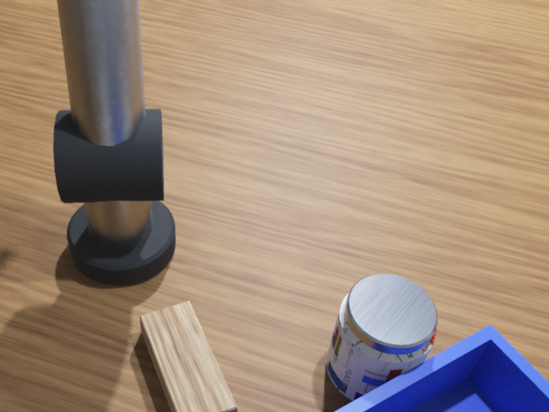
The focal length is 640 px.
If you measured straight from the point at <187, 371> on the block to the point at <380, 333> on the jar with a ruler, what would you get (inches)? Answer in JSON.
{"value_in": 7.3}

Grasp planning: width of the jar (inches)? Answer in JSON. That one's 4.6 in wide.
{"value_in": 4.6}

